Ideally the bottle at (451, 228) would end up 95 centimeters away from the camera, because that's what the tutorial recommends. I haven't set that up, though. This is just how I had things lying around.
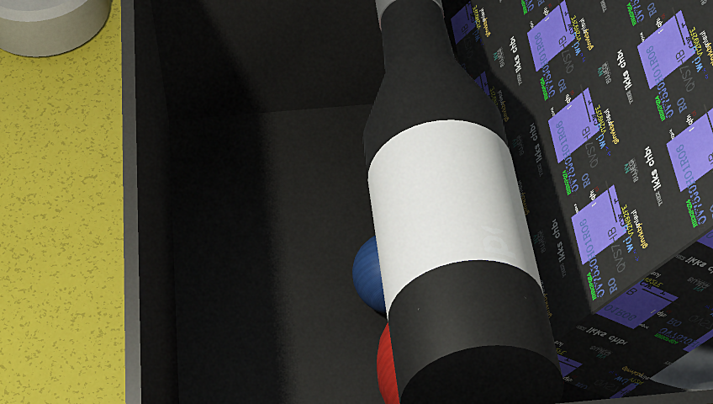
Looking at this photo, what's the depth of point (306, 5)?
77 centimeters
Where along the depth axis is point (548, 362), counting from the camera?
56 centimeters
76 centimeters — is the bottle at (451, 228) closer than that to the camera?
yes
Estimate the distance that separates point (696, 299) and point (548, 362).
9 centimeters
